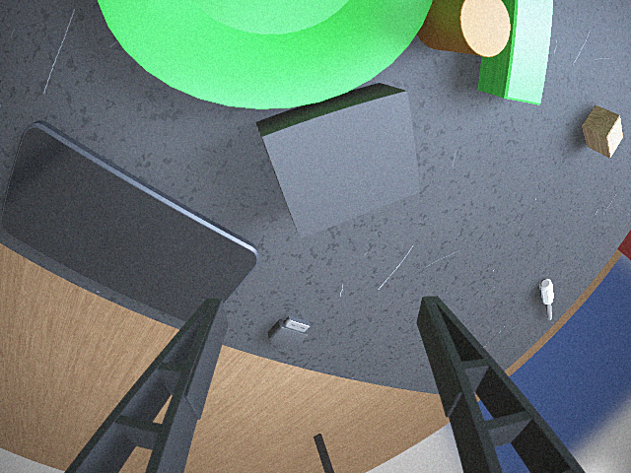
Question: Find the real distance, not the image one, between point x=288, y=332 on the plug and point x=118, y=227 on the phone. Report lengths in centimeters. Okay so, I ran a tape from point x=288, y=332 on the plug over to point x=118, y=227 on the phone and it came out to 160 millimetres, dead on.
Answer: 16 centimetres.

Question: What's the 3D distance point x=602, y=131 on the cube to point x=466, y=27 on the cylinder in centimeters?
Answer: 23.8 centimetres.

